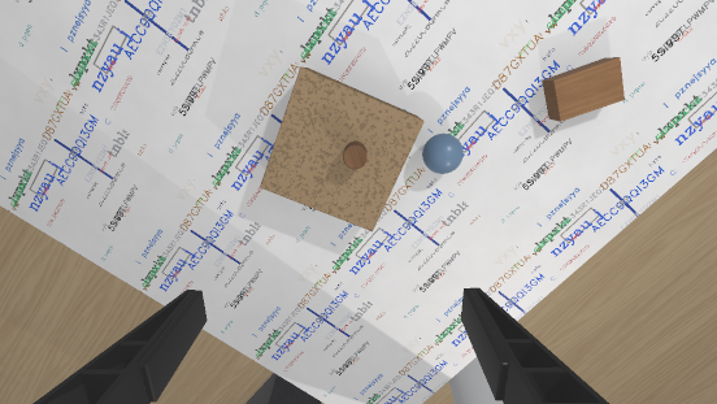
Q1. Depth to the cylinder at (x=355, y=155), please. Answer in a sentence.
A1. The camera is 13.7 inches from the cylinder at (x=355, y=155).

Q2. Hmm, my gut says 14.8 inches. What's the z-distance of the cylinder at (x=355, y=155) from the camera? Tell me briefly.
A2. Maybe 13.7 inches.

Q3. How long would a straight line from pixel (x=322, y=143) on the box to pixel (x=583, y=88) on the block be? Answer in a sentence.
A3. My estimate is 10.4 inches.

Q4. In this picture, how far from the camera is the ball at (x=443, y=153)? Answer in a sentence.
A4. Its depth is about 15.1 inches.

